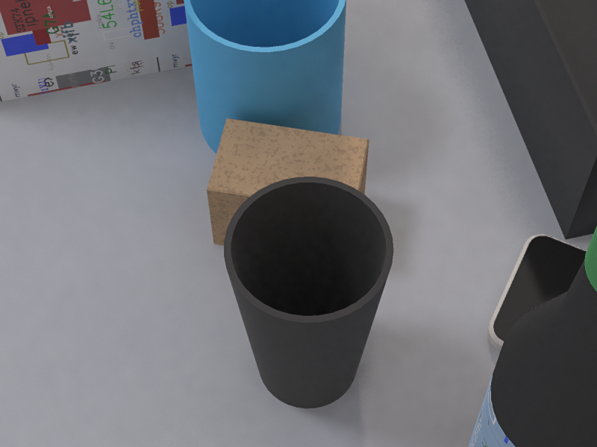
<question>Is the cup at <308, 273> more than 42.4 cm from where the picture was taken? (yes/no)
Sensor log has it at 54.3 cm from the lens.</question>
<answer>Yes</answer>
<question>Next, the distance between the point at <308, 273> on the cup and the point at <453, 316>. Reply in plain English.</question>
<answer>8.6 cm</answer>
